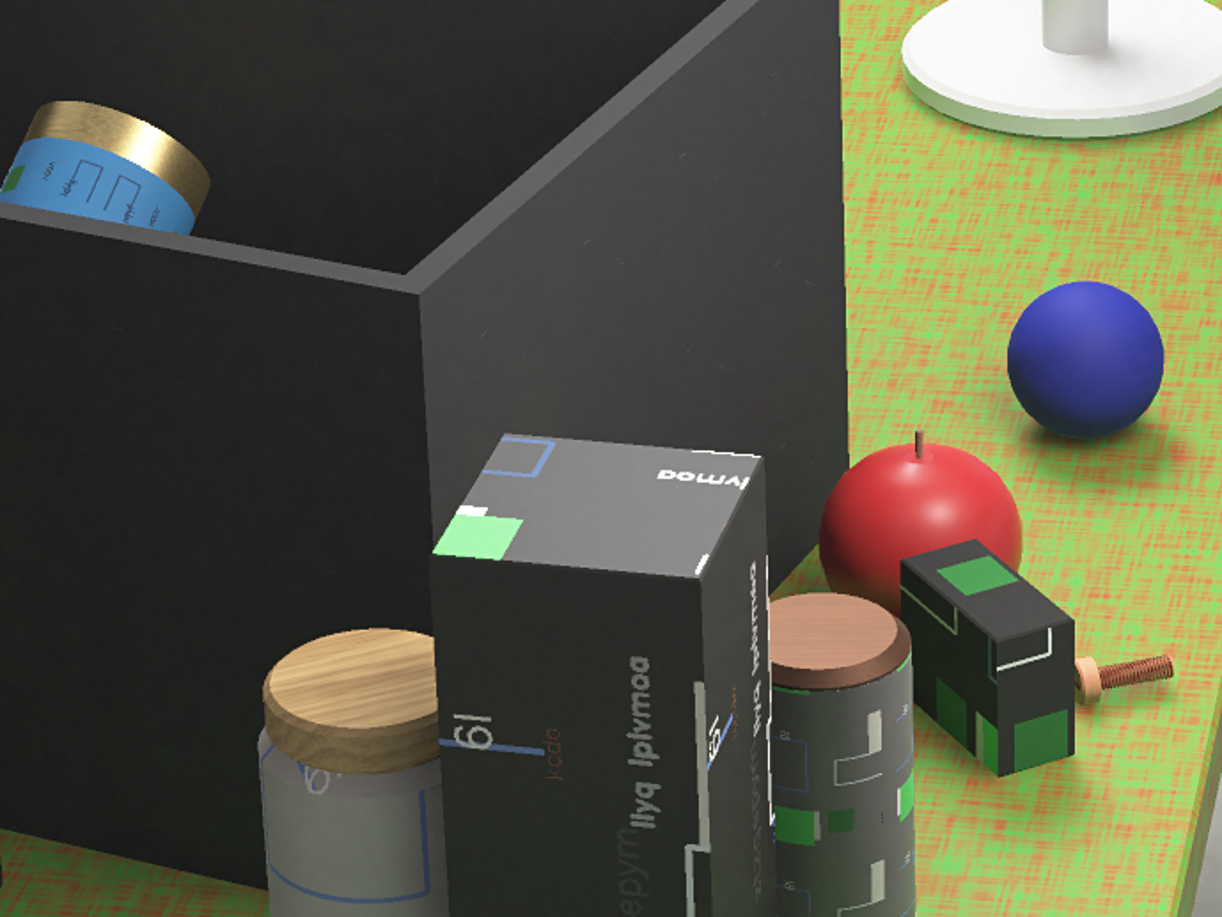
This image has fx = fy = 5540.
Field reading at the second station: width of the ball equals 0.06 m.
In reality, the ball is 0.06 m wide.
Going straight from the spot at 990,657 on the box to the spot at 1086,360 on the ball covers 0.24 m.
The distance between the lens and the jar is 1.68 m.
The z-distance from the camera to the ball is 2.15 m.
